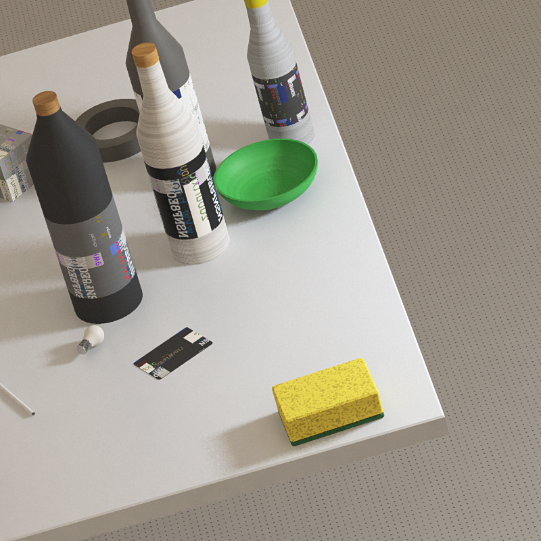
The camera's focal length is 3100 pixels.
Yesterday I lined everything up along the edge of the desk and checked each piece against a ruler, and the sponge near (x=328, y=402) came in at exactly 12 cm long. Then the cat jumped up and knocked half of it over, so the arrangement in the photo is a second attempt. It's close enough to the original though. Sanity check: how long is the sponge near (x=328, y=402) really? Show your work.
True size = 12.0 cm (as stated)
Answer: 12.0 cm
